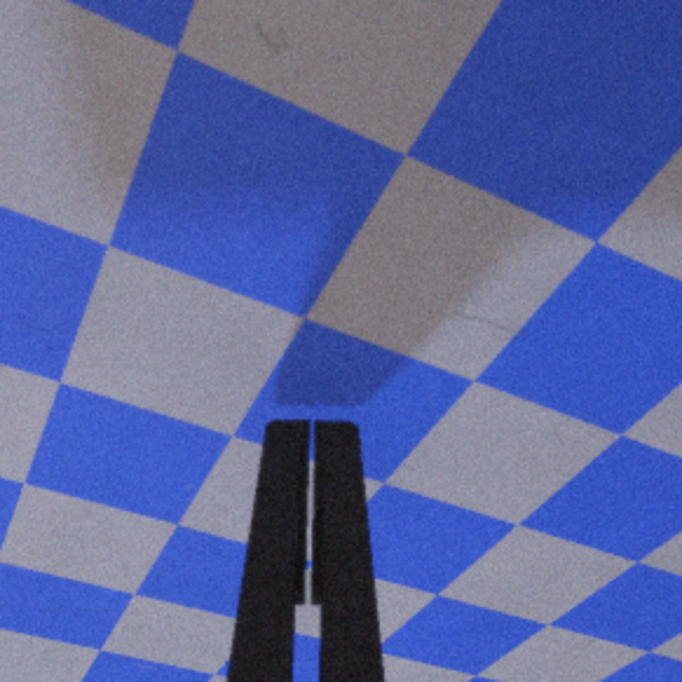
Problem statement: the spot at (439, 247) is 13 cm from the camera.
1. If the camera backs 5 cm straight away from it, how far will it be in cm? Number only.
18
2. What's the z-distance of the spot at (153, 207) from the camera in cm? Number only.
12.3
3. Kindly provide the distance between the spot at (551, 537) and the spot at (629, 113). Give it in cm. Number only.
12.4
